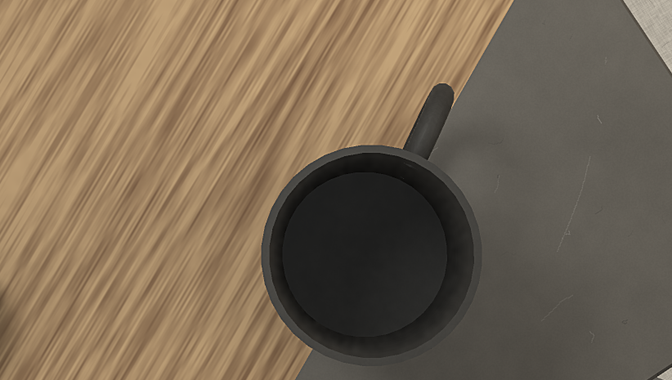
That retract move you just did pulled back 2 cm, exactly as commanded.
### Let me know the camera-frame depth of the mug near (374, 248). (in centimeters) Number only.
52.4

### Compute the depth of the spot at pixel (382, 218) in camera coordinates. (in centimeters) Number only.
52.5

